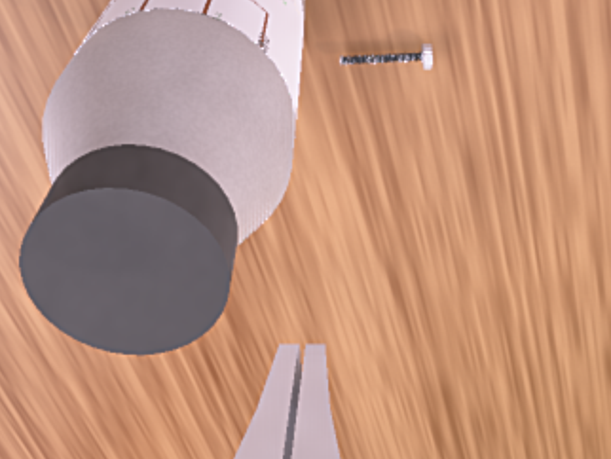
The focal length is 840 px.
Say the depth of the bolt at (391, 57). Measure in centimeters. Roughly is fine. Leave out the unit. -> 24
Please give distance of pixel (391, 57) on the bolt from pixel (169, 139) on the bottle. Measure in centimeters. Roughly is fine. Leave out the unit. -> 12
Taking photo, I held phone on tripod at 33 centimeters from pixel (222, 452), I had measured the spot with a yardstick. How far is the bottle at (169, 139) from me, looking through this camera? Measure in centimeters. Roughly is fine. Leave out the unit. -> 13
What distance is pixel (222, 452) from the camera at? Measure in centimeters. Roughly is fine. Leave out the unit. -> 33
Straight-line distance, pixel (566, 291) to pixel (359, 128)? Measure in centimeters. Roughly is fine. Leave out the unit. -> 10
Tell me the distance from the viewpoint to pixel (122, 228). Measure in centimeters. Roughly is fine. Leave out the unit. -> 12
